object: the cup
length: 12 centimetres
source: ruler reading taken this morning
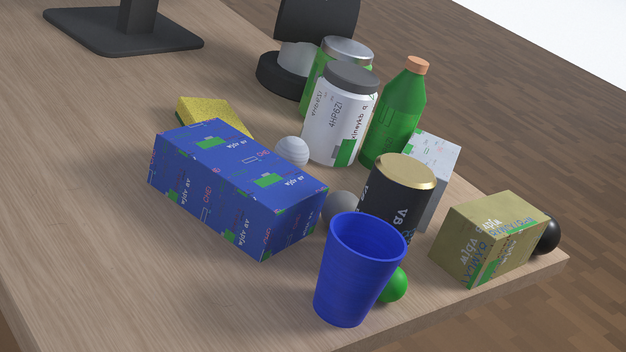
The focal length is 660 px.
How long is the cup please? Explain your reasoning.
Physical span = 12.0 cm, as given
So the length is 12.0 cm.
